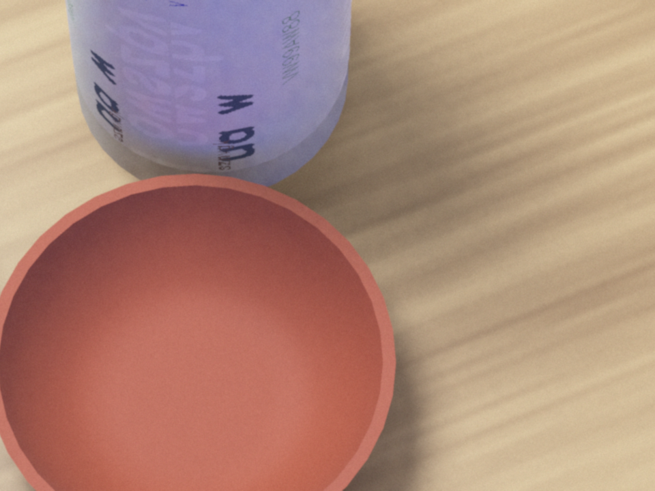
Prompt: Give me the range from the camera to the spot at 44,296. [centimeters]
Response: 78.9cm

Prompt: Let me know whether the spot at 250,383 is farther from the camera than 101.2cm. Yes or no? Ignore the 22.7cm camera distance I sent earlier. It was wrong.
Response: no

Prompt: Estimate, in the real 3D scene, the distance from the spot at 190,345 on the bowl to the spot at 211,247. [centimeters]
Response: 2.4cm

